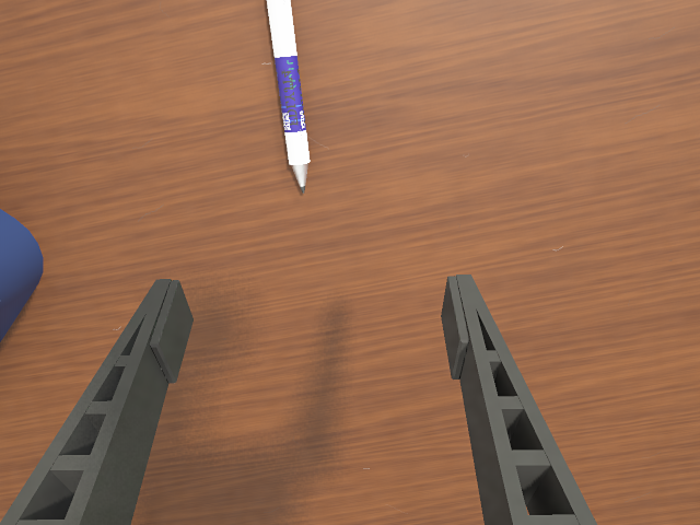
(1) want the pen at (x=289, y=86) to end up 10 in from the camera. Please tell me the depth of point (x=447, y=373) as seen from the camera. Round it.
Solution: 10 in
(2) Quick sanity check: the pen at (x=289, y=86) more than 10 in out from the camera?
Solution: no
